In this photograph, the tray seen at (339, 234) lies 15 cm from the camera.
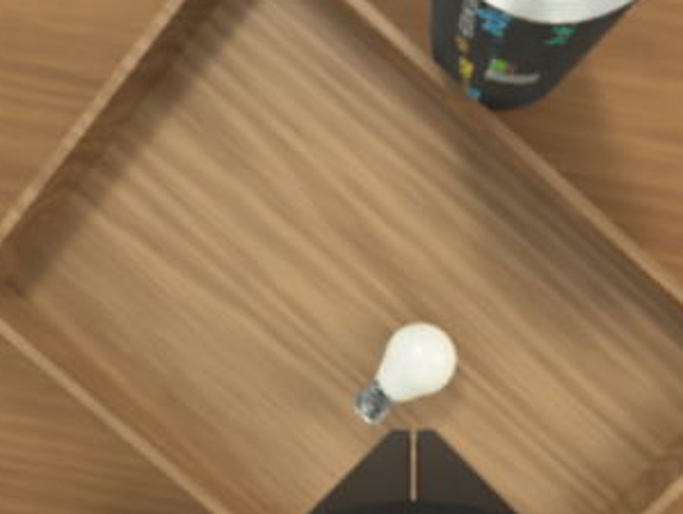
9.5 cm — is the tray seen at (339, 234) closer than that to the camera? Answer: No
